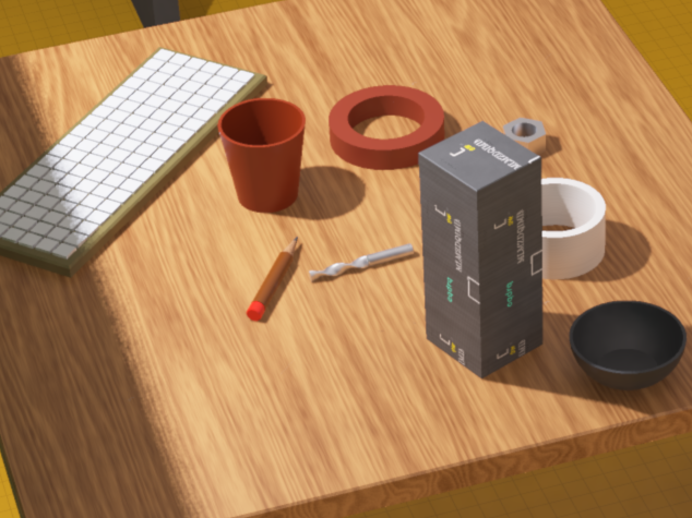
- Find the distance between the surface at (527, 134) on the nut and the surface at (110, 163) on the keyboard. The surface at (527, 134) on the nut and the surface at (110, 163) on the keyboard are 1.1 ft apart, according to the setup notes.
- 1.1 ft
